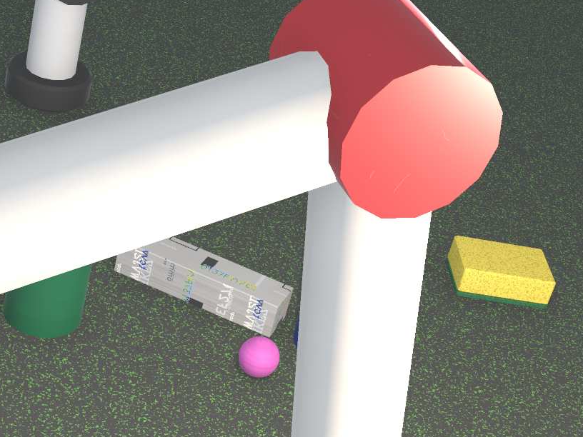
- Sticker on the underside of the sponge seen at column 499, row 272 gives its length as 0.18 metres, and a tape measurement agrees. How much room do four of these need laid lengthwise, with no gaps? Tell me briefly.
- That comes to 0.72 metres.
